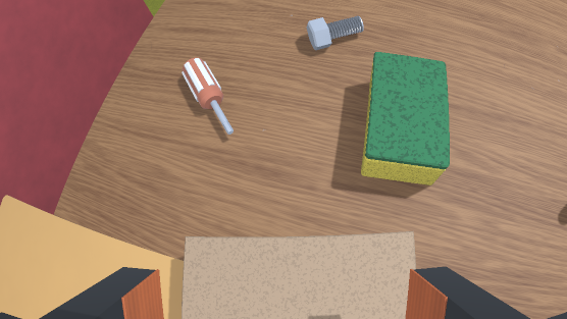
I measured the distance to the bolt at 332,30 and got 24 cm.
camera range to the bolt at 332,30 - 24 cm
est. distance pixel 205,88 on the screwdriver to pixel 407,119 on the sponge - 13.8 cm
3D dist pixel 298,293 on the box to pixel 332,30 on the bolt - 18.9 cm
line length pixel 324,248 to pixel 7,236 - 28.6 cm
